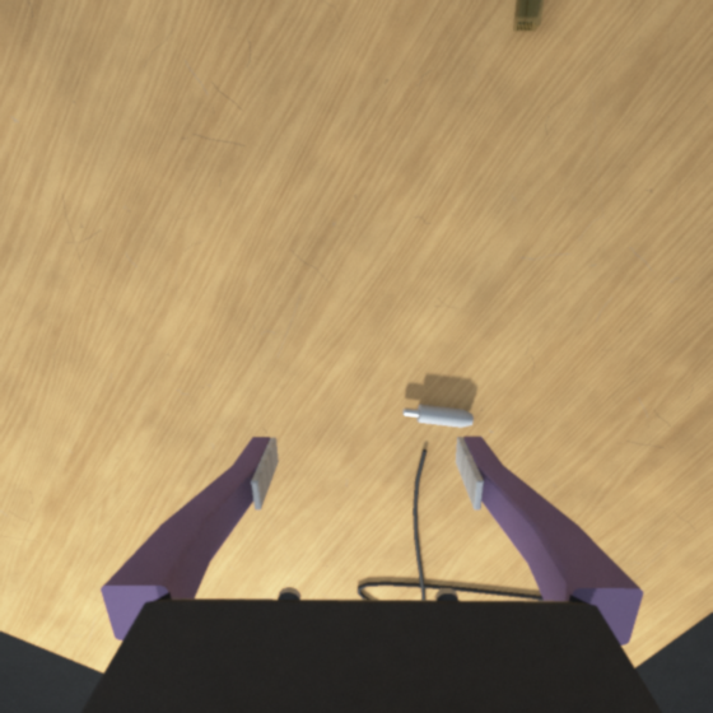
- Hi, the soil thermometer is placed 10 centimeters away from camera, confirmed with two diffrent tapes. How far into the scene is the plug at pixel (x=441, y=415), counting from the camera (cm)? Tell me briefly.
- Roughly 26.5 centimeters from the viewpoint.
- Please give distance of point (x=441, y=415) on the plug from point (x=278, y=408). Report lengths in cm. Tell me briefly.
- Roughly 11.4 centimeters.
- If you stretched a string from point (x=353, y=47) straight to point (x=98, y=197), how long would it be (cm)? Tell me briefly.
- Around 16.9 centimeters, point to point.
